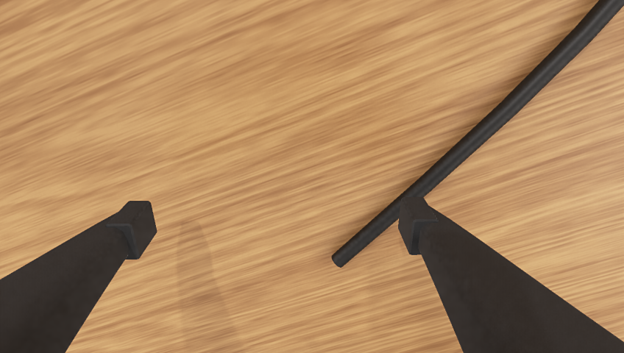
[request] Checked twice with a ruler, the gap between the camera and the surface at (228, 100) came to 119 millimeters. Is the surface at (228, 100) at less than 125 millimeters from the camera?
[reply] Yes
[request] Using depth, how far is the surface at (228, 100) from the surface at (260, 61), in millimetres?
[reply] 17
